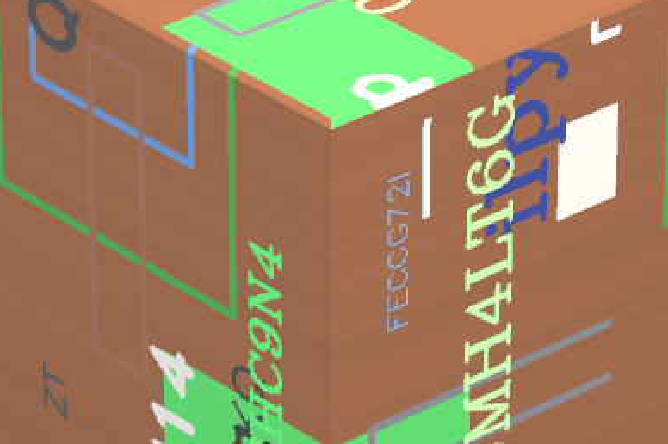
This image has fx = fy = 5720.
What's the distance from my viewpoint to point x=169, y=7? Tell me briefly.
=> The range from the camera to point x=169, y=7 is 0.642 metres.
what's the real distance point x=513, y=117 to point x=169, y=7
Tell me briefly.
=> Point x=513, y=117 and point x=169, y=7 are 0.041 metres apart.
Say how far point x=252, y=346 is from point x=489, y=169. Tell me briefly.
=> A straight line from point x=252, y=346 to point x=489, y=169 would be 0.034 metres long.
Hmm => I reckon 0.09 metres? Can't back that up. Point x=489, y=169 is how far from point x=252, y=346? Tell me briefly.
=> The distance from point x=252, y=346 to point x=489, y=169 is 0.034 metres.
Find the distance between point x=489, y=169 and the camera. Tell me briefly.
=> The distance from the camera to point x=489, y=169 is 0.638 metres.
